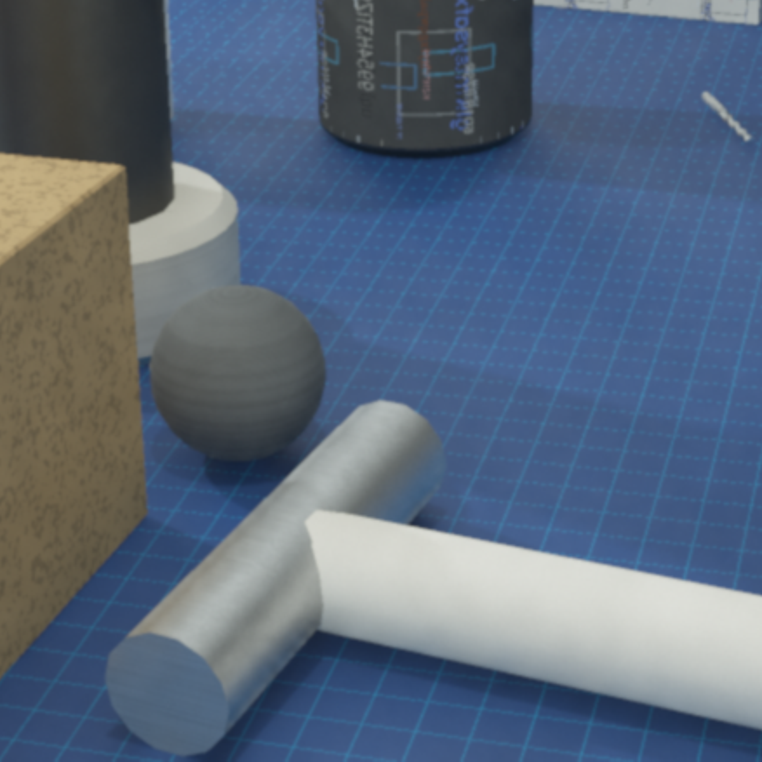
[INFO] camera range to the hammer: 42.8 centimetres
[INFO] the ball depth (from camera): 51.1 centimetres
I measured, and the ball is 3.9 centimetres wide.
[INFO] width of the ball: 3.9 centimetres
